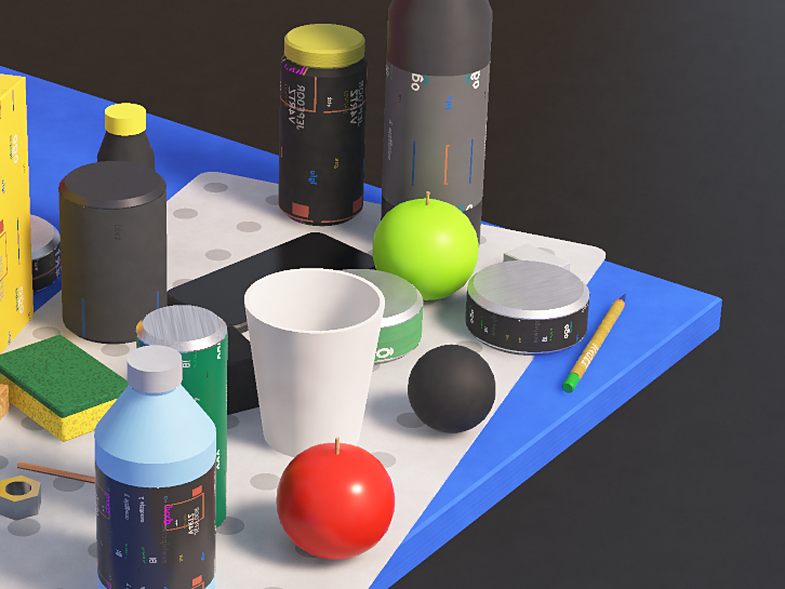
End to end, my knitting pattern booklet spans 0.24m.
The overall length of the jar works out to 0.15m.
